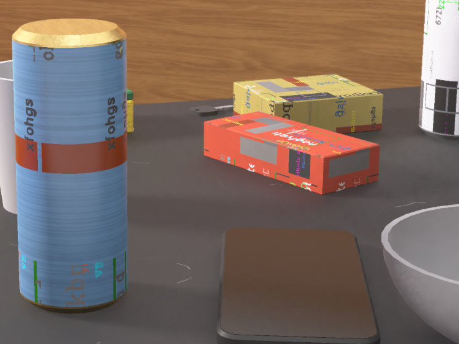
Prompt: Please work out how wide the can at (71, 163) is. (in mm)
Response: 52 millimeters

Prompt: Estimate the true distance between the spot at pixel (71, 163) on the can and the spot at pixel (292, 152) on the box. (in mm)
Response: 253 millimeters

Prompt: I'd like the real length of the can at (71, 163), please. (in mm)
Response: 139 millimeters

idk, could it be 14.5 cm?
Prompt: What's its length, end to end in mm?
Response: 139 millimeters

